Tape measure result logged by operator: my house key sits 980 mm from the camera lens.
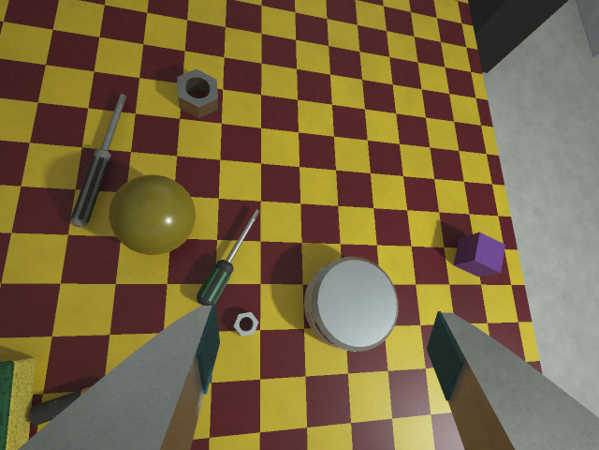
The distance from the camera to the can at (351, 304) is 315 mm.
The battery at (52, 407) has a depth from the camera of 257 mm.
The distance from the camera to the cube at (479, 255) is 367 mm.
